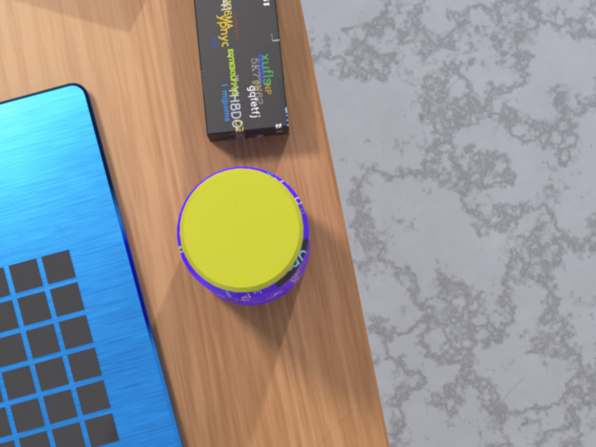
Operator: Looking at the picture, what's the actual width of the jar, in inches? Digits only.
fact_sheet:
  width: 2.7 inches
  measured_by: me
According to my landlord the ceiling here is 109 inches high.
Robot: 2.7
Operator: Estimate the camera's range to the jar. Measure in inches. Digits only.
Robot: 43
